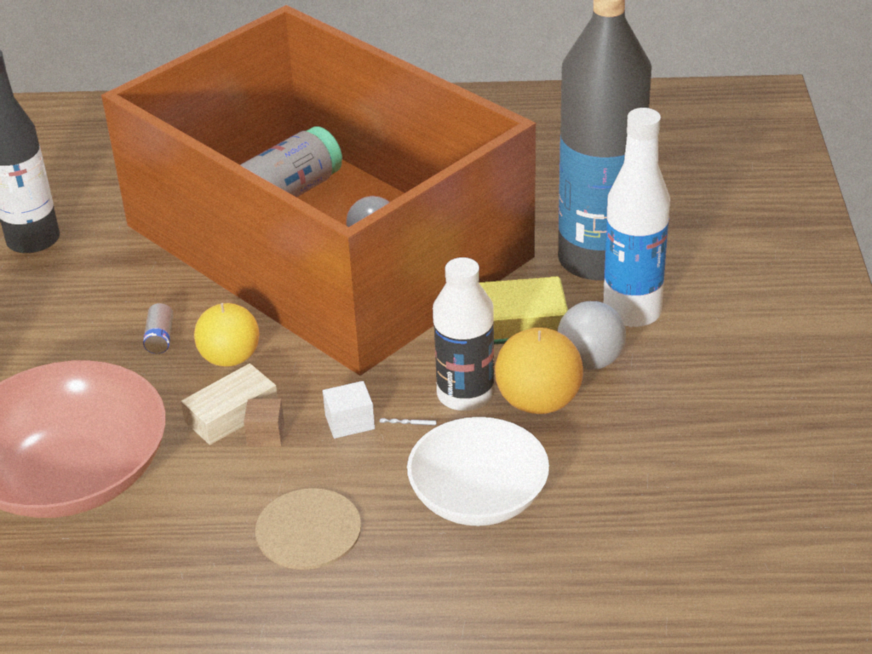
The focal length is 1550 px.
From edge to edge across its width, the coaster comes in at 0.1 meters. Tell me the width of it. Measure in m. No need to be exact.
0.1 meters
